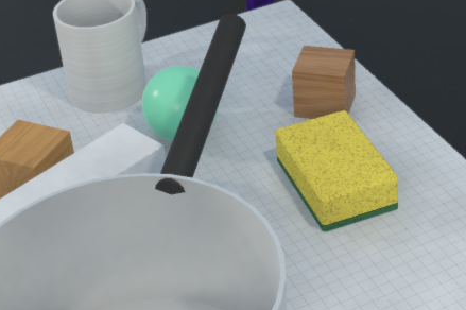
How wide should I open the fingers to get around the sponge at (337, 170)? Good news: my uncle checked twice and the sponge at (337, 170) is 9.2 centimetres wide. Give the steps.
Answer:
Real span ≈ 9.2 cm (as stated)
Answer: 9.2 cm
